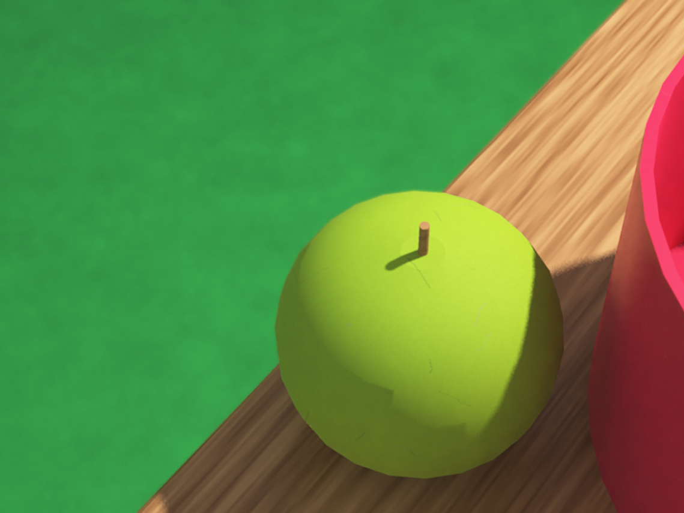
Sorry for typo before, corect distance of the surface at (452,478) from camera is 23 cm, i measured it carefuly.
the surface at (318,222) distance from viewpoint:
95 cm.
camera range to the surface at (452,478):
23 cm.
